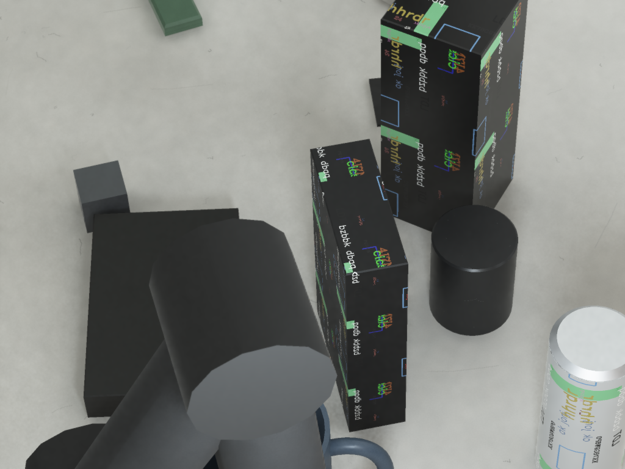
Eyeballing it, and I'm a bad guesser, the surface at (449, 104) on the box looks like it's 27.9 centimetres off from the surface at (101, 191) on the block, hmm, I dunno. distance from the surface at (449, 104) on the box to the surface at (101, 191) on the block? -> The vector from the surface at (449, 104) on the box to the surface at (101, 191) on the block has a length of 25.5 centimetres.
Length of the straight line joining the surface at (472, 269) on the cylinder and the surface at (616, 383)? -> Taking depth into account, the surface at (472, 269) on the cylinder and the surface at (616, 383) are 15.5 centimetres apart.
